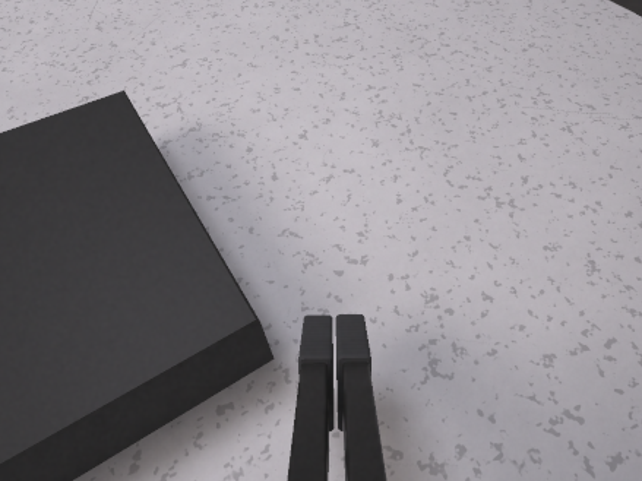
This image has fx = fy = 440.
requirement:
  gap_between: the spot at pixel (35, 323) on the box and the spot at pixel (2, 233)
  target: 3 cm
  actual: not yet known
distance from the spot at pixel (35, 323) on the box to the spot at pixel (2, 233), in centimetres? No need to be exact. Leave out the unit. 4
